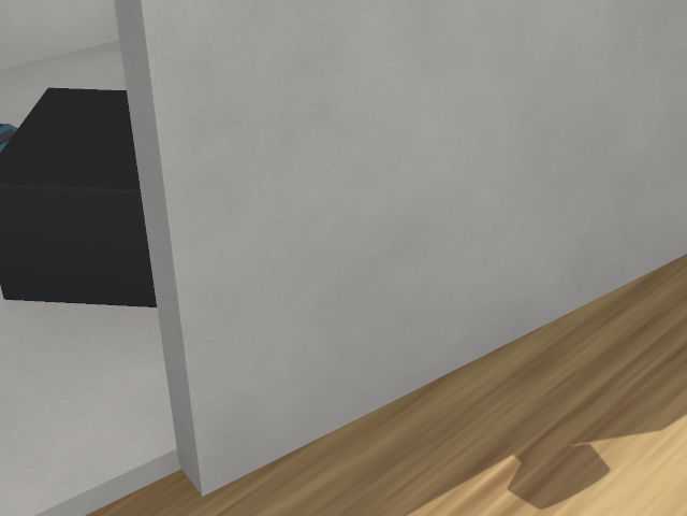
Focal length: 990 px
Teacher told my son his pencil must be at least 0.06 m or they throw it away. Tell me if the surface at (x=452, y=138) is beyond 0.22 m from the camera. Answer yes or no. Yes.
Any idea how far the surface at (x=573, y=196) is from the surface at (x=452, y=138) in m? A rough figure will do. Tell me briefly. Around 0.06 m, point to point.
